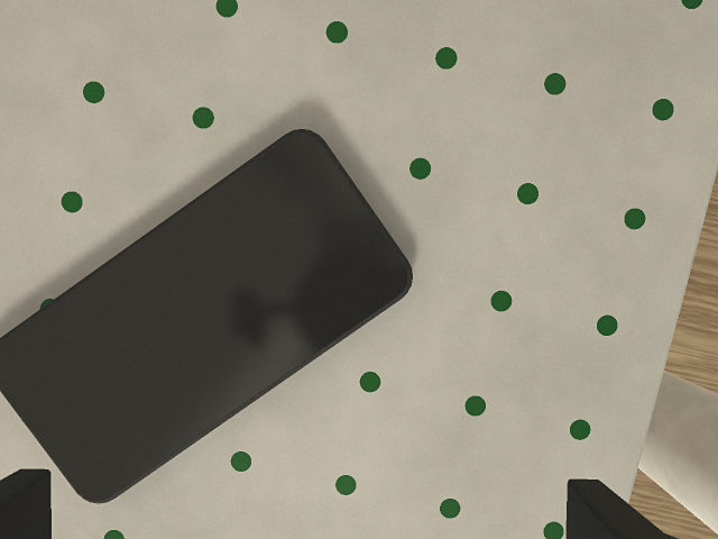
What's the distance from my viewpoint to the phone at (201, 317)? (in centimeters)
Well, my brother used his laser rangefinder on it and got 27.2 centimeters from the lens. 27.2 centimetres
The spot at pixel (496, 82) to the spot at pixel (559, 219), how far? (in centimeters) about 7.3 centimetres
